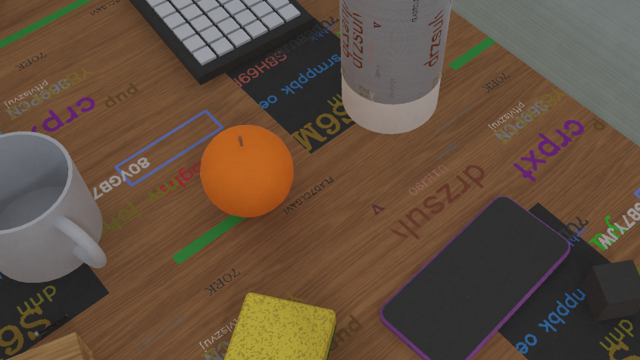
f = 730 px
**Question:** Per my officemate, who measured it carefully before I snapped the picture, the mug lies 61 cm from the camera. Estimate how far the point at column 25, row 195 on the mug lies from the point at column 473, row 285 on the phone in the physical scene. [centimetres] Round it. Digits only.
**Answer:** 38

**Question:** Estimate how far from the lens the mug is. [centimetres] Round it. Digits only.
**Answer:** 61

